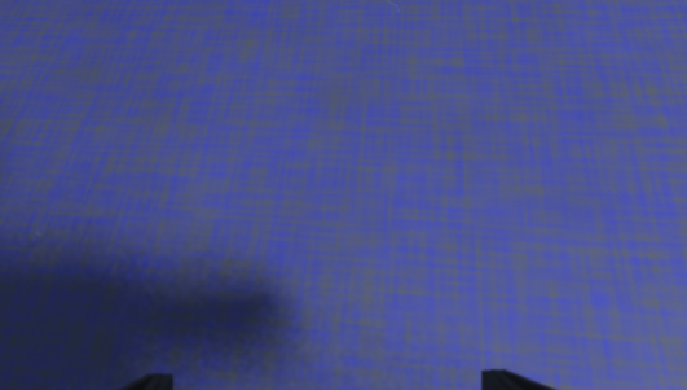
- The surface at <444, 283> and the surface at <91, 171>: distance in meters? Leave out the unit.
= 0.174
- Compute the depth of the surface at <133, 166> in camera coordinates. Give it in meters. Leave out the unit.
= 0.267
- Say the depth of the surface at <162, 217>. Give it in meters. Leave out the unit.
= 0.252
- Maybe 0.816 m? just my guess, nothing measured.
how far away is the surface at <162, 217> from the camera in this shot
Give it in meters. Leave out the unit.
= 0.252
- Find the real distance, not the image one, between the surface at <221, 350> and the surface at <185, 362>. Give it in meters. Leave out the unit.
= 0.015
